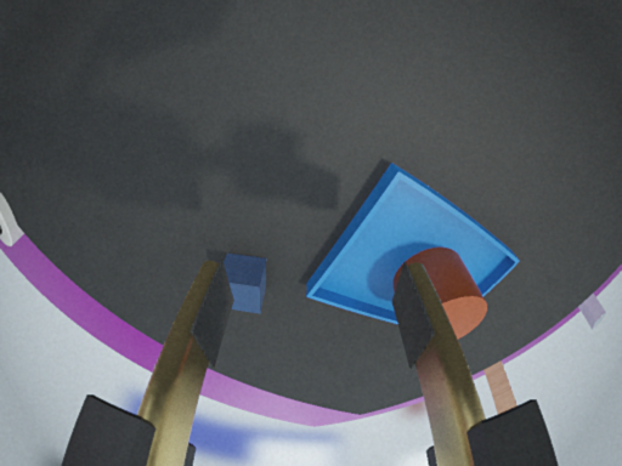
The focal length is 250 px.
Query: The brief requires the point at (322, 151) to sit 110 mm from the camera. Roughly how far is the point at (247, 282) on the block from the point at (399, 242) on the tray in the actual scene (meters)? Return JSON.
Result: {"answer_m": 0.101}
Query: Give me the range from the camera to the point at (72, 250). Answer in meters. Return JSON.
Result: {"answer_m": 0.178}
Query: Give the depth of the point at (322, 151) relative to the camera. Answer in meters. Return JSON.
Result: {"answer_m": 0.125}
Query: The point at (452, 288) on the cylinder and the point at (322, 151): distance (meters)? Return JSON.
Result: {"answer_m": 0.108}
